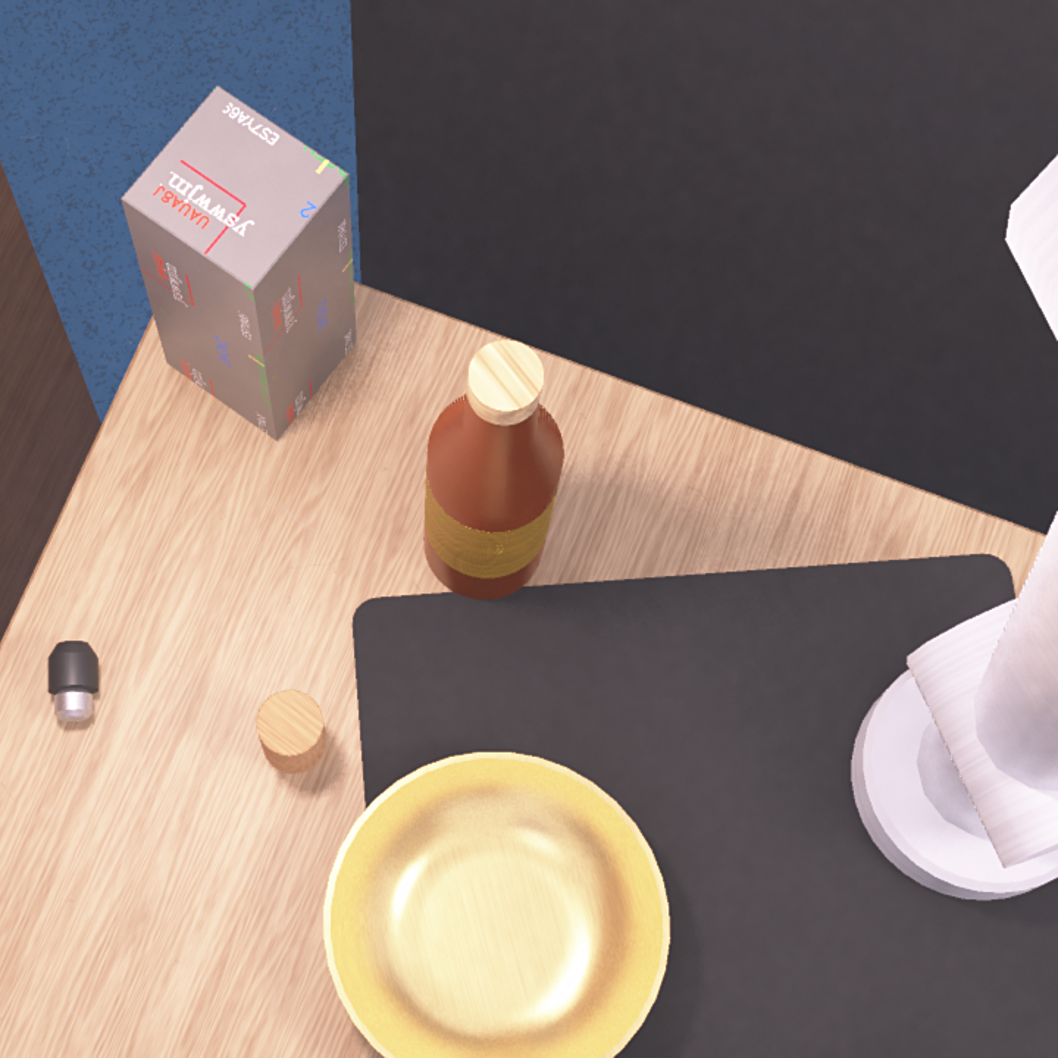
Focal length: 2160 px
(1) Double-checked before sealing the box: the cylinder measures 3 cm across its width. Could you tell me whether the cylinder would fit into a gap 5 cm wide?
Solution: Yep.
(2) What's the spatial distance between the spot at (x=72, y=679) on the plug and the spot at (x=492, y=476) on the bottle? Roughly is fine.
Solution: Roughly 25 cm.
